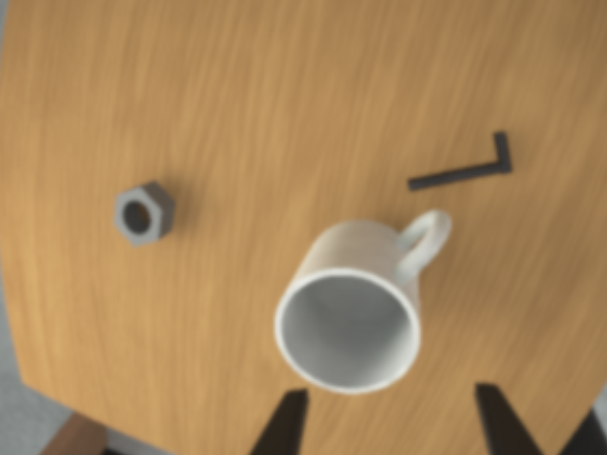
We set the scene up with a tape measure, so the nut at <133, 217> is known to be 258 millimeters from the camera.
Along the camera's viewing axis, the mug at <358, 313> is 248 millimeters out.
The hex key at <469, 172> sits 206 millimeters from the camera.
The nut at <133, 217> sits 258 millimeters from the camera.
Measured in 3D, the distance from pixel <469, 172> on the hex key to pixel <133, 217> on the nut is 195 millimeters.
